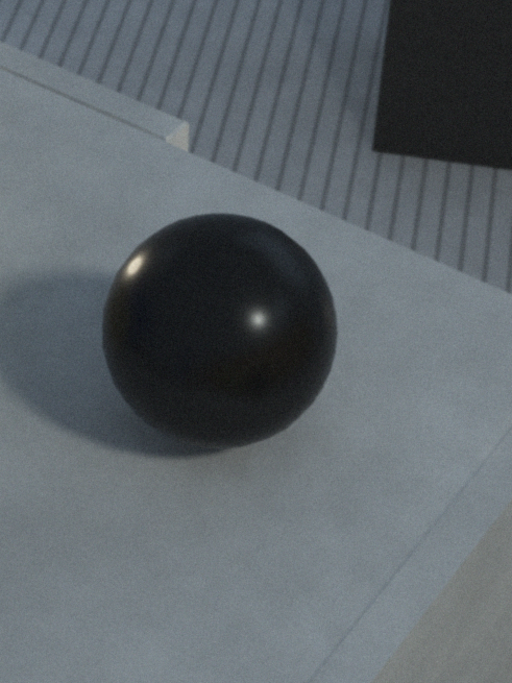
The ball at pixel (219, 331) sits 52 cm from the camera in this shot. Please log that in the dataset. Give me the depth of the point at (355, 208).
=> 285.1 cm
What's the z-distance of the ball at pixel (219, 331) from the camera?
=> 52 cm
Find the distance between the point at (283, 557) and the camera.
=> 53.7 cm
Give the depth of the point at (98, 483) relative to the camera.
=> 55.4 cm
